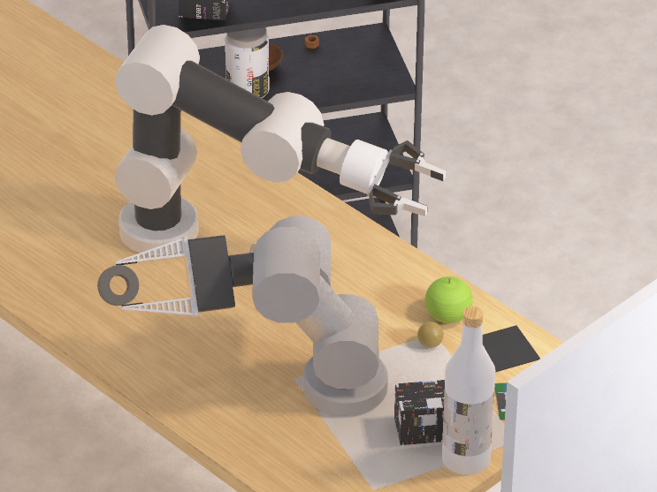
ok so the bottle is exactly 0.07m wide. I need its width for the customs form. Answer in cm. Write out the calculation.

Actual size = 7.0 cm (your figure)
So the width is 7.0 cm.
